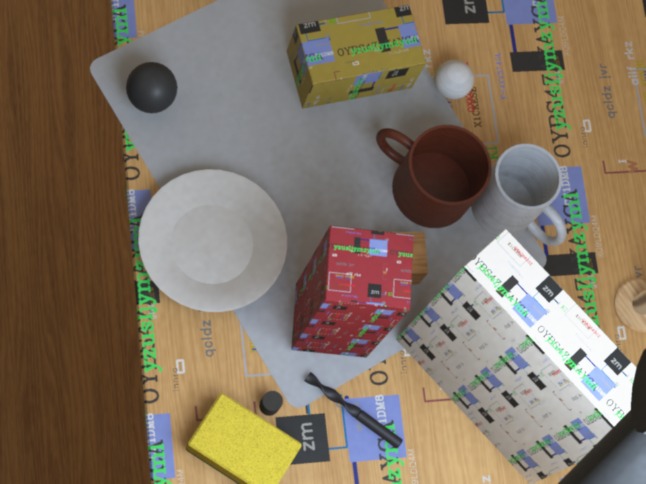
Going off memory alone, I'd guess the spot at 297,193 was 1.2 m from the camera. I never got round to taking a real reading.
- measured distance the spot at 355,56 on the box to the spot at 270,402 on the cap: 0.4 m
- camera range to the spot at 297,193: 1.6 m
